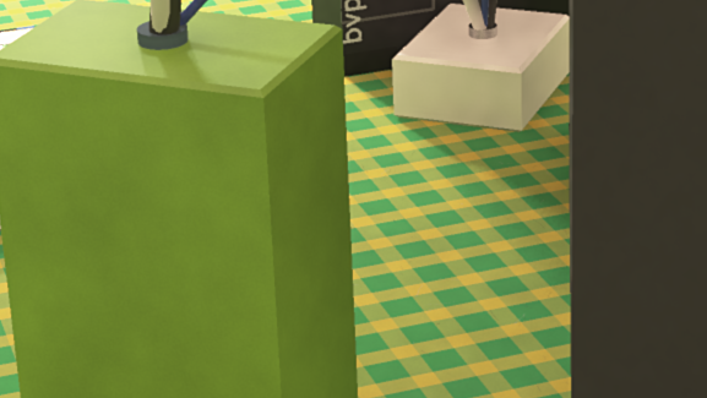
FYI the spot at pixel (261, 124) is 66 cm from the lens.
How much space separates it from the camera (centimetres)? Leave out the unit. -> 66
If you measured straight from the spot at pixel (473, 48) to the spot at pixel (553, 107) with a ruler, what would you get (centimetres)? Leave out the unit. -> 5.4
